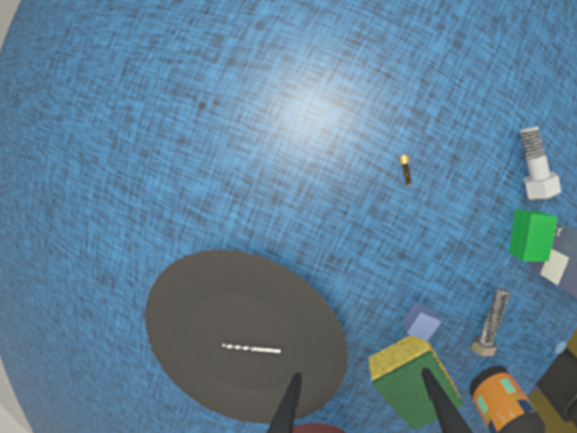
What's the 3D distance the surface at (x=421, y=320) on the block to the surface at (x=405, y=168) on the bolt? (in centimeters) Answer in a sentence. I'd say 12.7 cm.
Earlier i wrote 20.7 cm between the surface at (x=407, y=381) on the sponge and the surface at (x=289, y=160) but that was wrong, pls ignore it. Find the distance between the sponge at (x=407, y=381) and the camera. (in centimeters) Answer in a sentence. The depth is 20.5 cm.
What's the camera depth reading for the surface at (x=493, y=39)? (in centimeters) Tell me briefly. About 17.7 cm from the camera.
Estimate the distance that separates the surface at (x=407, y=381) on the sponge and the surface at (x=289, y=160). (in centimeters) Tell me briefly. Just about 21.2 cm.
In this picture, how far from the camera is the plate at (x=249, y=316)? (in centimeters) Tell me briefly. About 25.5 cm.
